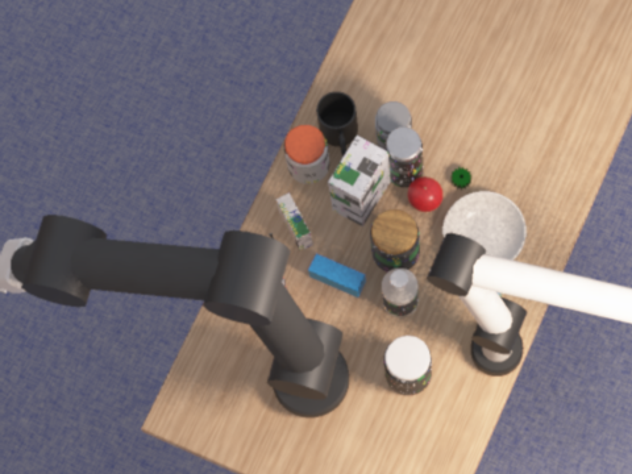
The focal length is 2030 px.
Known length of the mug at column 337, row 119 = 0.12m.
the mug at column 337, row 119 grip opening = 0.07m
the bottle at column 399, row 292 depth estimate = 3.58m
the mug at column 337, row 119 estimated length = 0.12m
